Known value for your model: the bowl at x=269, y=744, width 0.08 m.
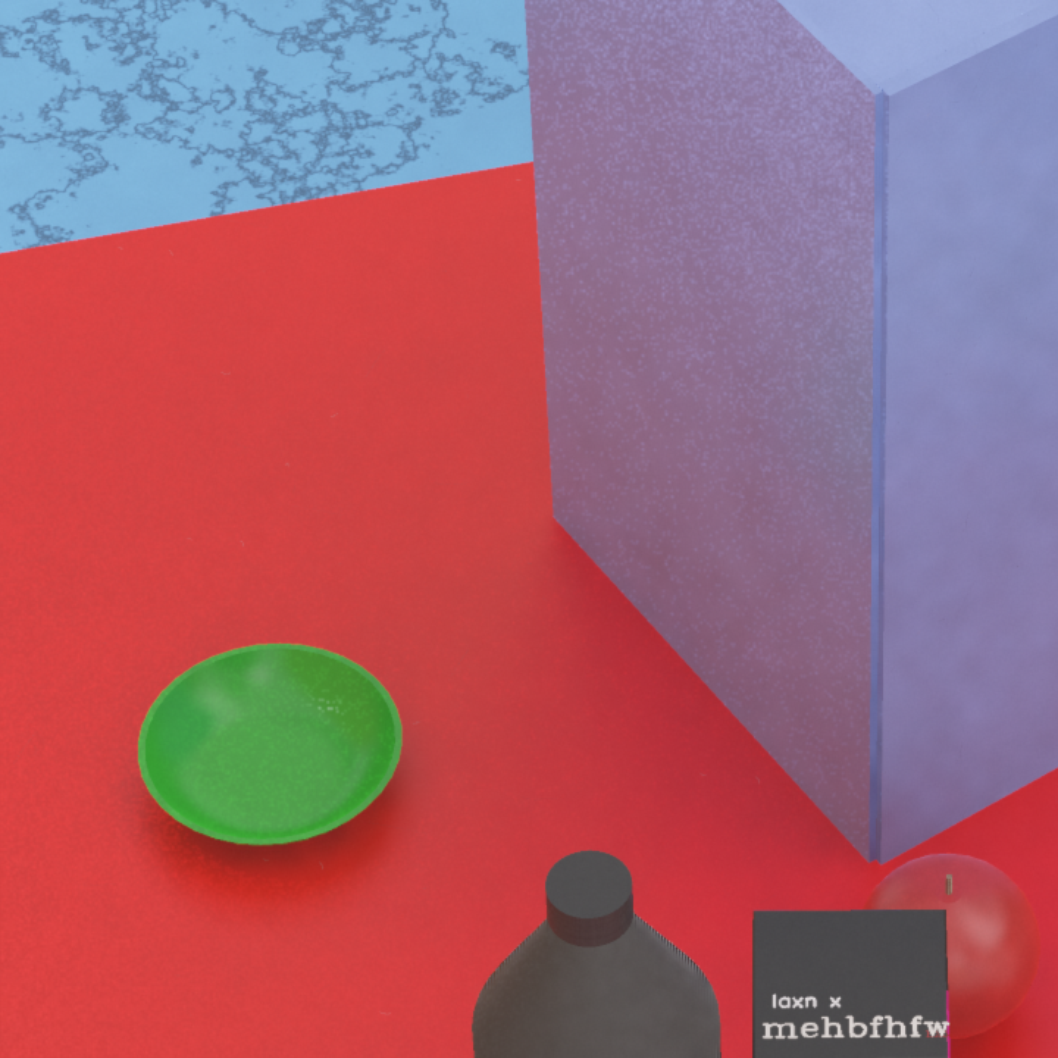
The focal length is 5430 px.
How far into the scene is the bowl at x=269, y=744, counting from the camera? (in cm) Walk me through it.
Physical size = 8.0 cm (from the question)
Edge pixels: (138, 745), (401, 745)
Size in the image = 401 - 138 = 263 px
Depth = focal length × physical size / size in the image = 5430 × 8.0 / 263 = 165.2 cm
